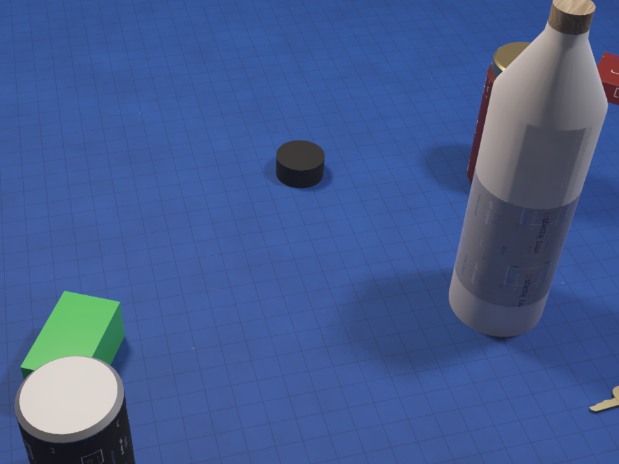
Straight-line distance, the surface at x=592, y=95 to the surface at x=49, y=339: 0.468m.
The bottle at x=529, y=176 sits 0.709m from the camera.
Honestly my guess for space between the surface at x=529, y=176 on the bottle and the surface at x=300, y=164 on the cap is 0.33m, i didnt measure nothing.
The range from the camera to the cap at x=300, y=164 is 0.965m.
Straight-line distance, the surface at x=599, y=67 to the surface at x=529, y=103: 0.499m.
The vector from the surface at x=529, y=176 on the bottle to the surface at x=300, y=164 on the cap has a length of 0.314m.
